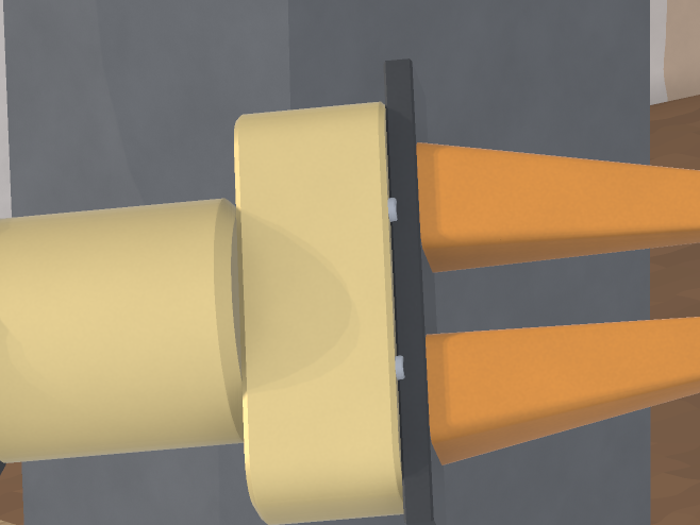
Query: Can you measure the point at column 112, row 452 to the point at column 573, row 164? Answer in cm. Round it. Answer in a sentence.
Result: From the point at column 112, row 452 to the point at column 573, row 164 it is 11 cm.
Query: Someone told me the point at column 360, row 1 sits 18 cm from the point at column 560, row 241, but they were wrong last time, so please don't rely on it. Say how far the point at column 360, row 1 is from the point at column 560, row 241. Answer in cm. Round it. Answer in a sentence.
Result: The 3D distance between the point at column 360, row 1 and the point at column 560, row 241 comes to 178 cm.
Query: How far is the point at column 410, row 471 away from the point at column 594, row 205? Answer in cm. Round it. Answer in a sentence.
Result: A string stretched from the point at column 410, row 471 to the point at column 594, row 205 would measure 7 cm.
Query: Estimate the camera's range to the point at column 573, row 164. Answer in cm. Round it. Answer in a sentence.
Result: The camera depth at the point at column 573, row 164 is 102 cm.
